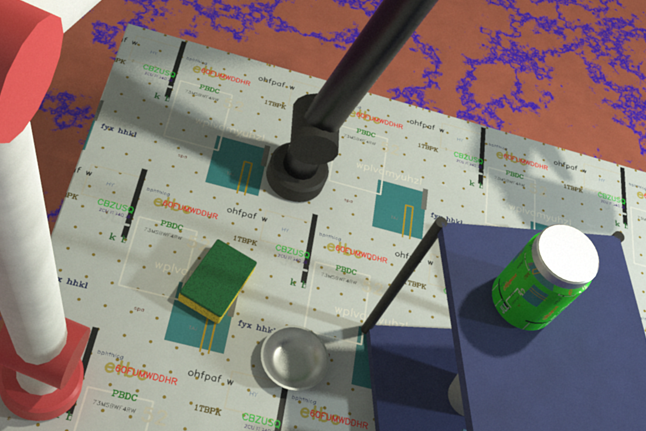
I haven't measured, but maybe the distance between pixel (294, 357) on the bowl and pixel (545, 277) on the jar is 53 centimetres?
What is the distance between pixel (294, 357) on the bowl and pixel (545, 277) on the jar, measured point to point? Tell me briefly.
Around 42.2 centimetres, point to point.
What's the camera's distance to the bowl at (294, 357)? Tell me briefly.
Roughly 122.8 centimetres.
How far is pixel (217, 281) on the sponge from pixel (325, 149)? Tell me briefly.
22.6 centimetres or so.
